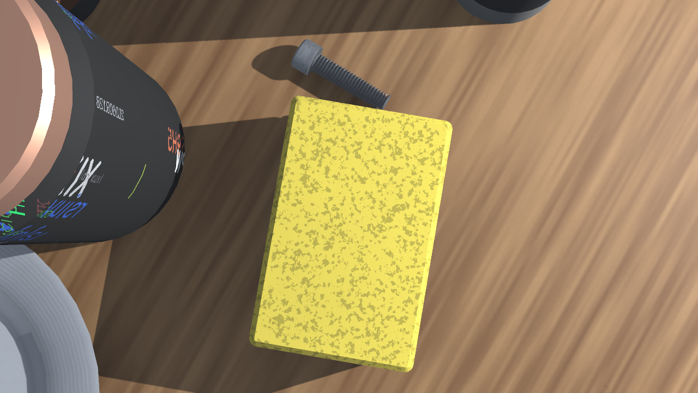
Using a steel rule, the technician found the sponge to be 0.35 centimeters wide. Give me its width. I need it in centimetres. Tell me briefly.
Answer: 0.35 centimeters can't be right. It looks like about 5.7 centimeters.
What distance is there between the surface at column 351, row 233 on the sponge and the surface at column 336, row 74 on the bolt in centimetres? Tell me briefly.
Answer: My estimate is 6.9 centimeters.
